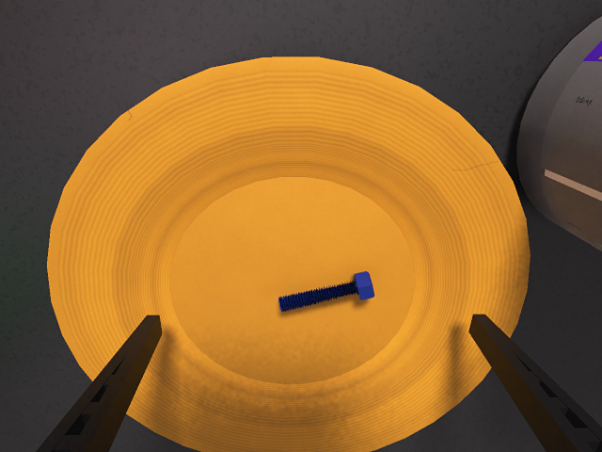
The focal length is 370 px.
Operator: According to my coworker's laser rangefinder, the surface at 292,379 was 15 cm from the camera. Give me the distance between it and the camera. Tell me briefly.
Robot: According to the information above, 15 cm.
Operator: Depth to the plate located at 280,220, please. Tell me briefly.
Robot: The camera is 12.1 cm from the plate located at 280,220.
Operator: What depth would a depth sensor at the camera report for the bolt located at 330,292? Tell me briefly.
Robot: That's 12.6 cm.
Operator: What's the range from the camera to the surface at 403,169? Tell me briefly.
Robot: It's 10.9 cm away.
